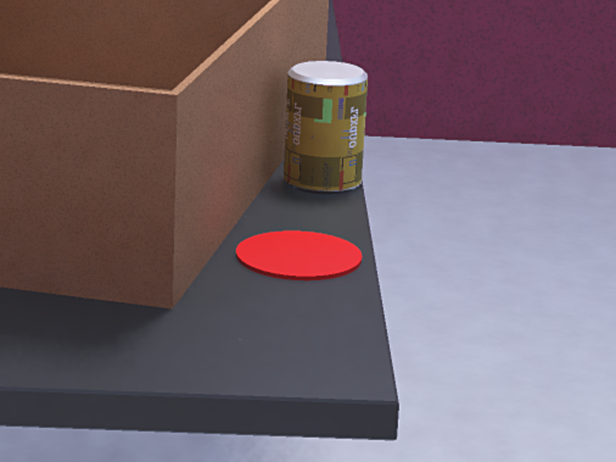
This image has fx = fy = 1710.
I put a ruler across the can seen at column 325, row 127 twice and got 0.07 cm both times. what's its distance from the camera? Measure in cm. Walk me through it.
0.07 cm can't be right, so I'll go by the picture.
True span ≈ 7.2 cm
Opposite edges: (286, 125), (364, 129)
Span in pixels = √((364 − 286)² + (129 − 125)²) = 78 px
Distance from the camera = focal length × true span / span in pixels = 1710 × 7.2 / 78 = 157.8 cm
